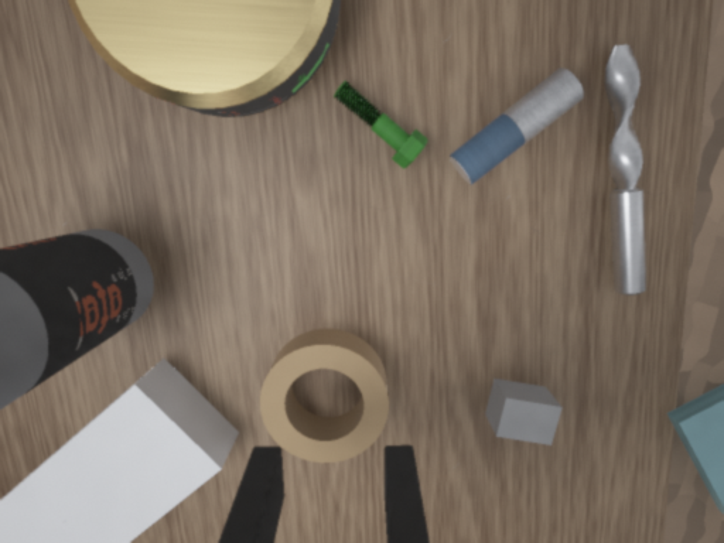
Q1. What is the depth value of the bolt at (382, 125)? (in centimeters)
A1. 17.2 cm

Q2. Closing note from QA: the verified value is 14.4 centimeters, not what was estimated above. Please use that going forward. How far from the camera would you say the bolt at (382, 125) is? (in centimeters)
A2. 14.4 cm

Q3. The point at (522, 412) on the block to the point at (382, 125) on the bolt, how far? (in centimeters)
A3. 10.5 cm

